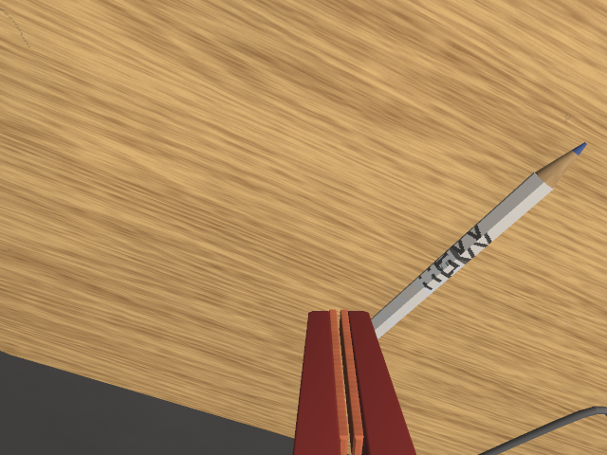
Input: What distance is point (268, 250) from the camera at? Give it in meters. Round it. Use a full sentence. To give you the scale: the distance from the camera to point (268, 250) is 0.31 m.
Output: Point (268, 250) has a depth from the camera of 0.31 m.
